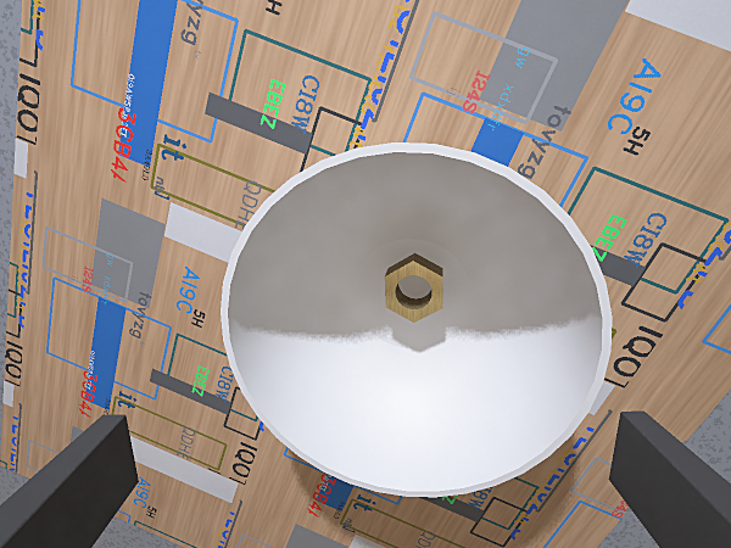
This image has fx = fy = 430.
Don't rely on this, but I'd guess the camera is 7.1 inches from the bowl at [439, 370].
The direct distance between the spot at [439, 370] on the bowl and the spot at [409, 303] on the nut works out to 1.6 inches.
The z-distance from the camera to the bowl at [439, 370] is 8.3 inches.
